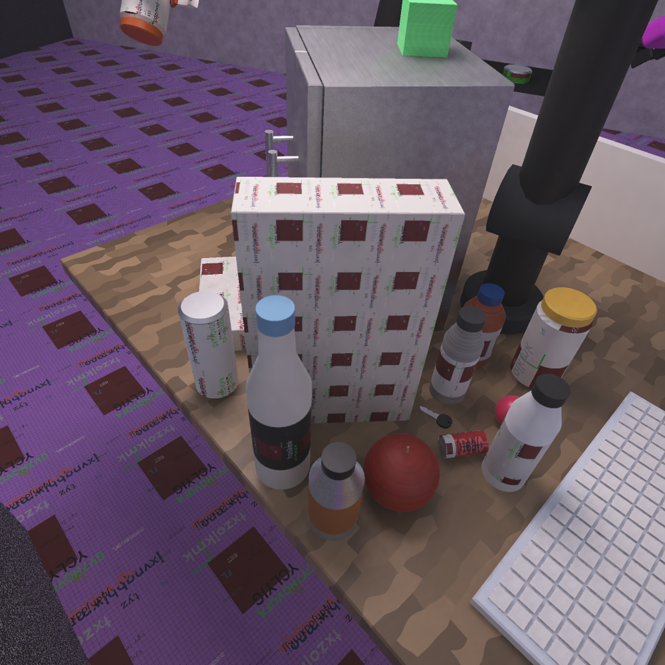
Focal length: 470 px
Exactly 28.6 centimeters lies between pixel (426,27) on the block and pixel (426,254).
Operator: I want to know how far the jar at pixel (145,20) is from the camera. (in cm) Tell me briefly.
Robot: 78.7 cm from the camera.
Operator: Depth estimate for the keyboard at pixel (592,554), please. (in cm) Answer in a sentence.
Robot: It's 46.9 cm away.
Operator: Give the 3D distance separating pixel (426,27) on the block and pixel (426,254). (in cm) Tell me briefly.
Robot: Straight line: 28.6 cm.
